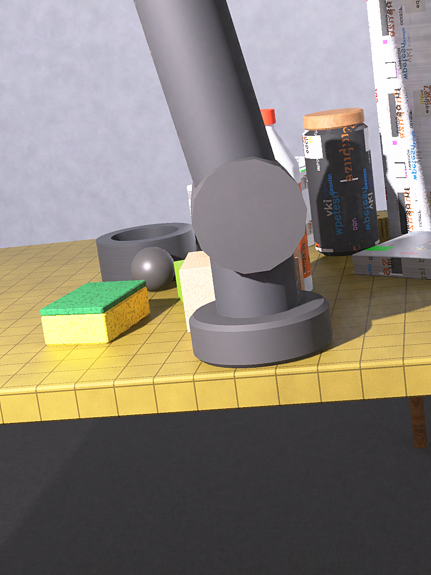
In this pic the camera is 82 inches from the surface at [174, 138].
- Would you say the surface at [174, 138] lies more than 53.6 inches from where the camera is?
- Yes.
